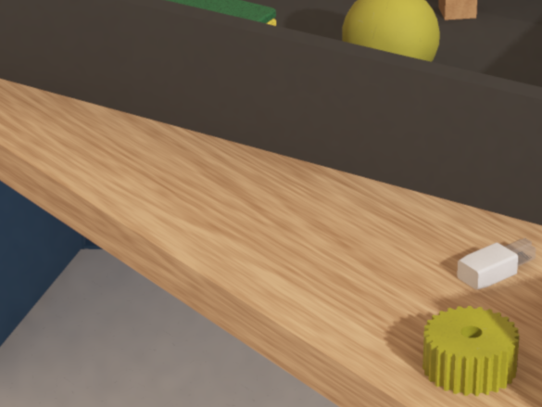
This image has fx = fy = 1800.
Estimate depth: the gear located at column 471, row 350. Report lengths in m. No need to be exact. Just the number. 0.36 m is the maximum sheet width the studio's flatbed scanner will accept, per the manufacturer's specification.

0.85

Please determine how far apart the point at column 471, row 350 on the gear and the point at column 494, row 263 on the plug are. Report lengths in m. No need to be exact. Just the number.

0.09

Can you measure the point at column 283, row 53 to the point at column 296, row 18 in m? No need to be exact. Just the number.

0.2

